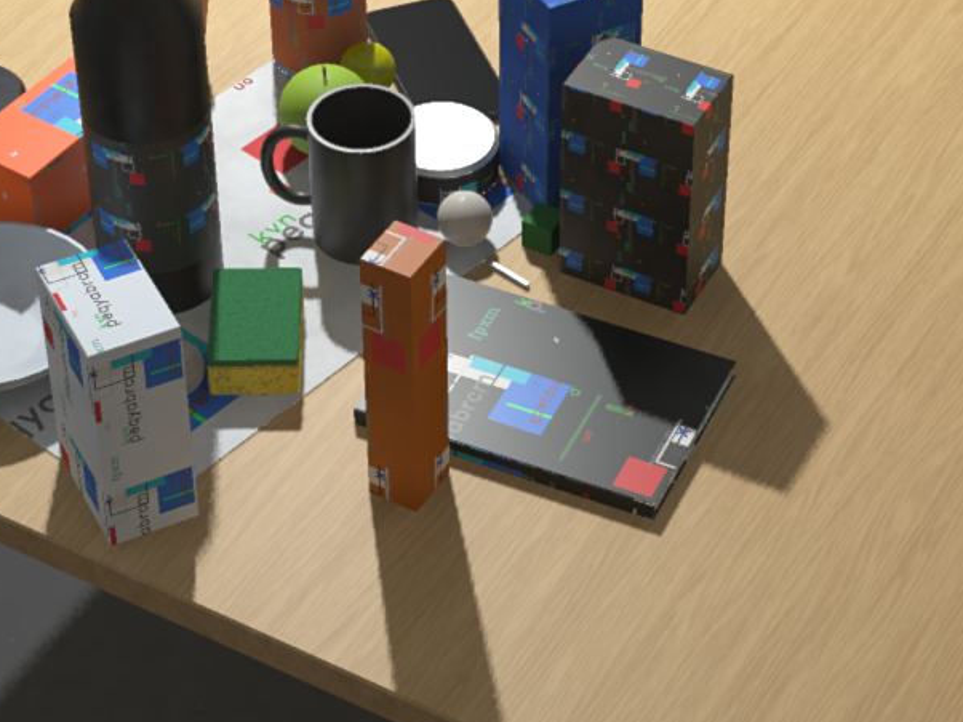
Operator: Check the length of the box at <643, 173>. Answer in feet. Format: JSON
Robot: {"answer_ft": 0.6}
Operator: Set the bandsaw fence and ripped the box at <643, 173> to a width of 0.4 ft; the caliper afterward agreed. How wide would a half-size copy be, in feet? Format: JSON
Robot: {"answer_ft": 0.2}
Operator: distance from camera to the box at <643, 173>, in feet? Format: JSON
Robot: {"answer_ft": 7.2}
